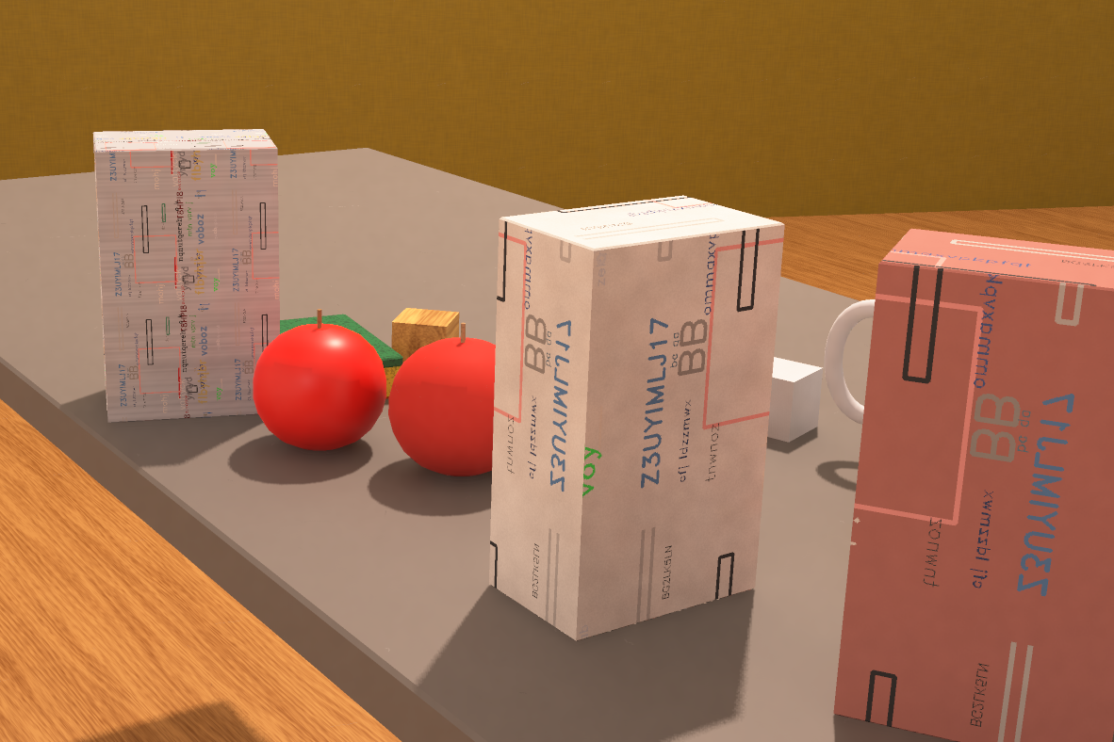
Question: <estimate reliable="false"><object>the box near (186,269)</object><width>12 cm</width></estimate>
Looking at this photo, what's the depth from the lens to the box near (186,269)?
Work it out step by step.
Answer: Actual size ≈ 9.8 cm
Edges: (99, 277), (278, 269)
Apparent size = √((278 - 99)² + (277 - 269)²) = 179 px
Focal length ≈ 1630 px
Distance from the camera = focal length × actual size / apparent size = 1630 × 9.8 / 179 = 89.2 cm
